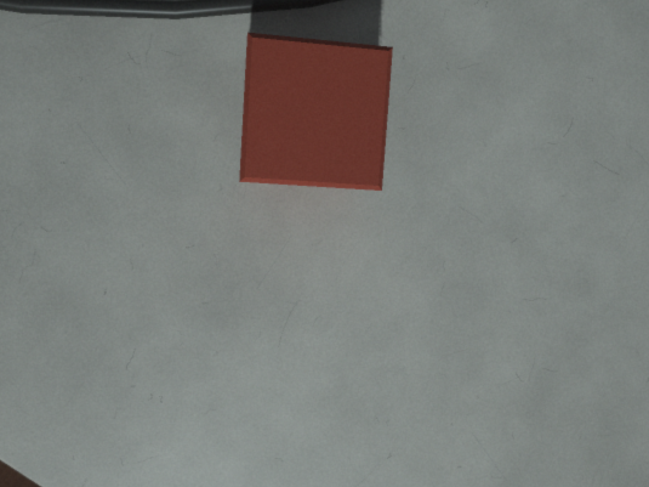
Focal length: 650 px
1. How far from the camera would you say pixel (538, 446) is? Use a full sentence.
The distance between the lens and pixel (538, 446) is 24.8 cm.
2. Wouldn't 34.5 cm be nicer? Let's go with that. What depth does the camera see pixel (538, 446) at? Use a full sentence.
The camera sees pixel (538, 446) at a depth of 24.8 cm.
